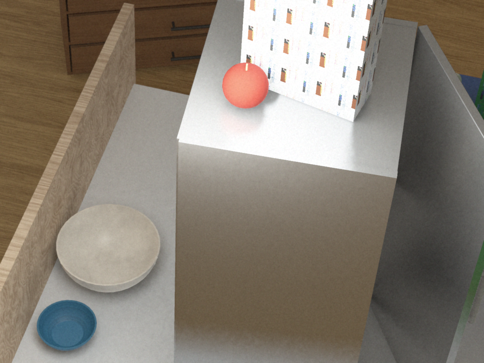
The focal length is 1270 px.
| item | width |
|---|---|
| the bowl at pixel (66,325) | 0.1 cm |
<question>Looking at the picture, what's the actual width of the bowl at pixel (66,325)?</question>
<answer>That 0.1 cm doesn't fit this picture. I'd estimate 0.1 m.</answer>
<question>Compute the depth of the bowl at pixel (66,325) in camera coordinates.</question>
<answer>Roughly 2.19 m.</answer>
